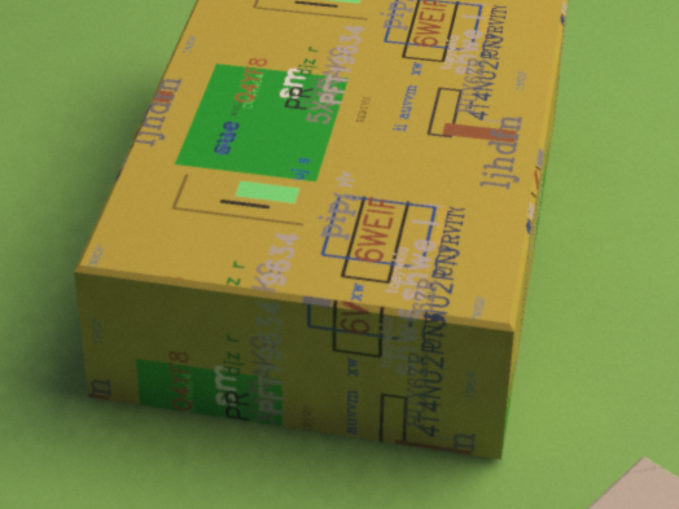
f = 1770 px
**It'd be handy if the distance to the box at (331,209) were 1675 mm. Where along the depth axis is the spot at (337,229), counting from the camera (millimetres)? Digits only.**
278

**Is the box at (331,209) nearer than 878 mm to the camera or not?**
yes

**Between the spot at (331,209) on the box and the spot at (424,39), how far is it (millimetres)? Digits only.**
51

